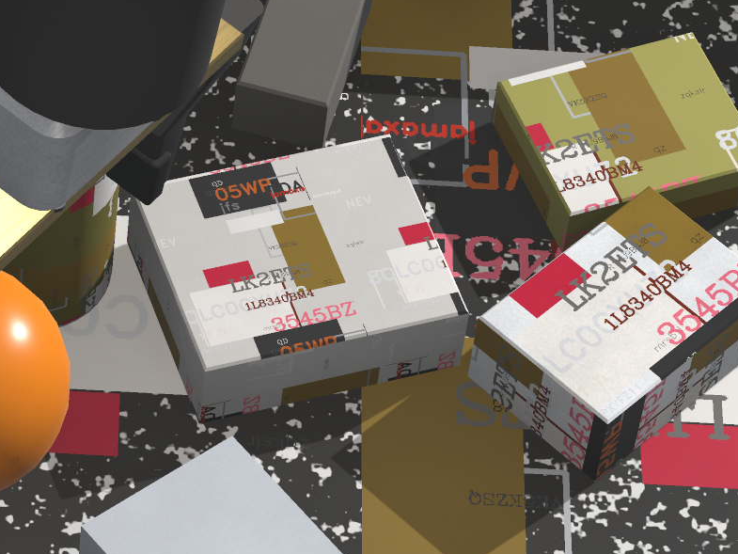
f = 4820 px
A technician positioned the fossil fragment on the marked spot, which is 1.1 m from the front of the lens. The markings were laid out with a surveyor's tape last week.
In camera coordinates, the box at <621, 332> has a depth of 1.5 m.
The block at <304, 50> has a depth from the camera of 1.5 m.
